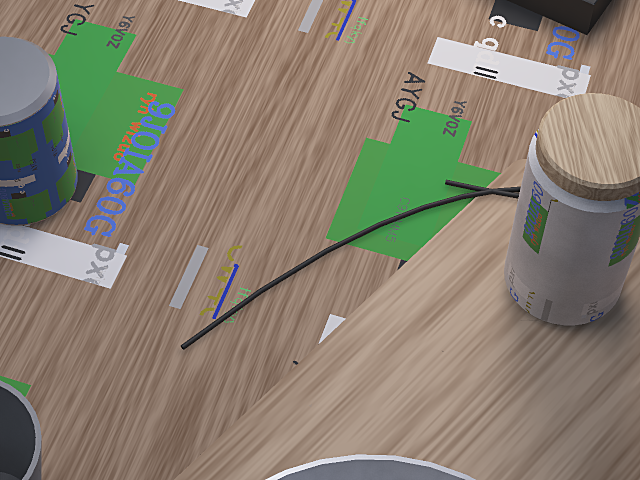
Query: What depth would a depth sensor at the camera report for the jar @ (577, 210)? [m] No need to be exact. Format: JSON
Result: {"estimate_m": 0.8}
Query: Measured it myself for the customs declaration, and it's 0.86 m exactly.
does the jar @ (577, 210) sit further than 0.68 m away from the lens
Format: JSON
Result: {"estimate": true}
